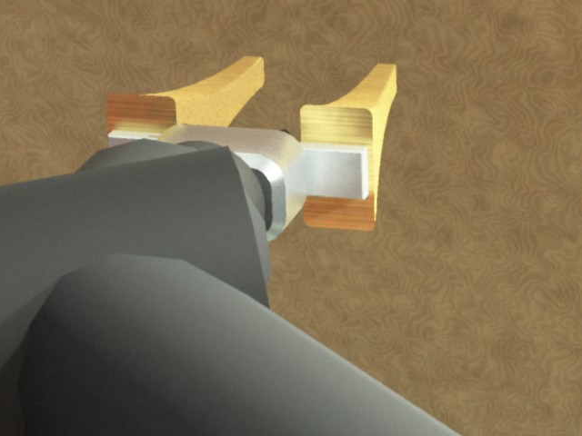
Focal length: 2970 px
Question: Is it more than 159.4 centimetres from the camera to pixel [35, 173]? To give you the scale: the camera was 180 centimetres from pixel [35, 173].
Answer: Yes.

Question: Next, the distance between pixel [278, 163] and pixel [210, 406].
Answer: Around 30.6 centimetres.

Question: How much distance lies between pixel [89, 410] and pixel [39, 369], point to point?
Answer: Around 4.2 centimetres.

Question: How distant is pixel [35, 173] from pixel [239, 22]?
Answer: Around 23.8 centimetres.

